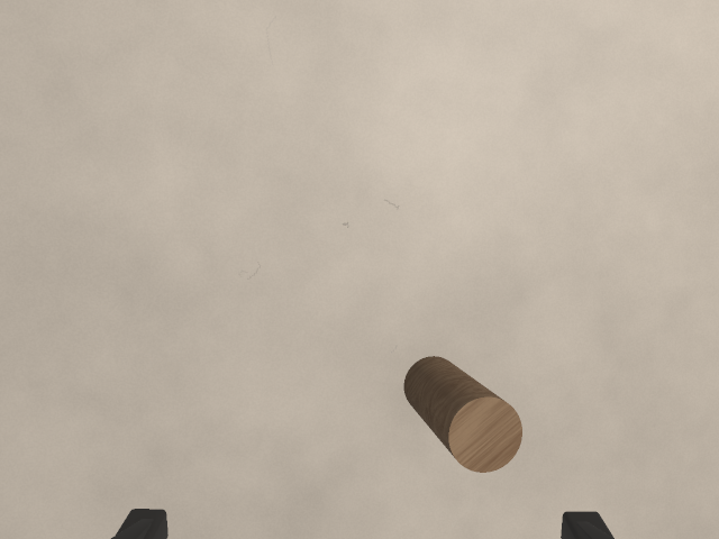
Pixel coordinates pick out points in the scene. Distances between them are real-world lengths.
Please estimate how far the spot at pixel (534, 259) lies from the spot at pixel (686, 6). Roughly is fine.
Between the spot at pixel (534, 259) and the spot at pixel (686, 6), the distance is 13 centimetres.
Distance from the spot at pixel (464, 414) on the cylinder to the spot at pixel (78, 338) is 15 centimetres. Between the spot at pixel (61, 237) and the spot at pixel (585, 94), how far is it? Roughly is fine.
The straight-line distance between the spot at pixel (585, 94) and the spot at pixel (61, 237) is 22 centimetres.
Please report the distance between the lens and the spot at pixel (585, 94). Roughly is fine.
The z-distance from the camera to the spot at pixel (585, 94) is 26 centimetres.
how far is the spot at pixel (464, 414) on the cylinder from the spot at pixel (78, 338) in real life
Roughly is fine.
The direct distance between the spot at pixel (464, 414) on the cylinder and the spot at pixel (78, 338) works out to 15 centimetres.
